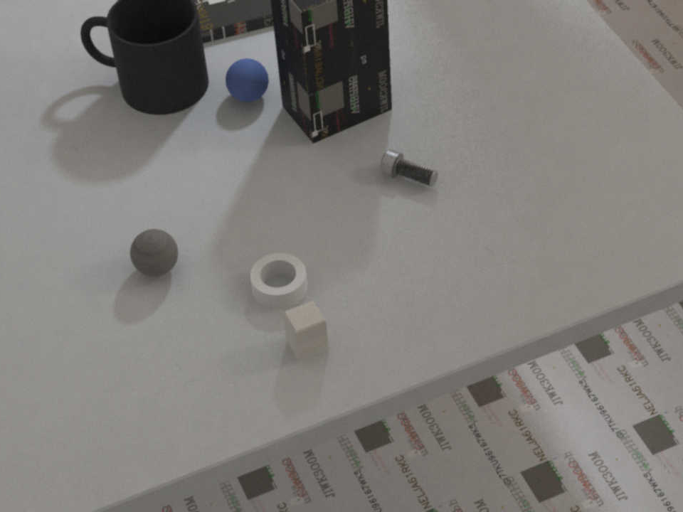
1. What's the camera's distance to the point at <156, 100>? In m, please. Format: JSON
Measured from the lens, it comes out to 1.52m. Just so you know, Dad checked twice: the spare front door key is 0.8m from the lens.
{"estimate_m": 1.52}
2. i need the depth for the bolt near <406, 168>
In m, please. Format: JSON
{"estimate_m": 1.44}
